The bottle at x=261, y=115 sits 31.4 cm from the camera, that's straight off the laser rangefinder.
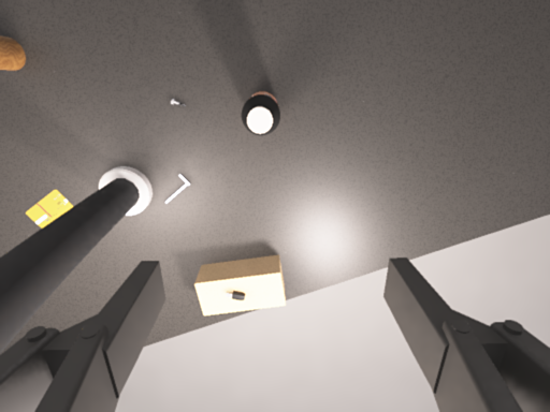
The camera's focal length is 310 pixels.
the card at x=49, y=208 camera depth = 50.4 cm
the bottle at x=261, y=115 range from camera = 31.4 cm
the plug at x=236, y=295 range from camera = 49.6 cm
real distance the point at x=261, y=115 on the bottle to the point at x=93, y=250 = 40.9 cm
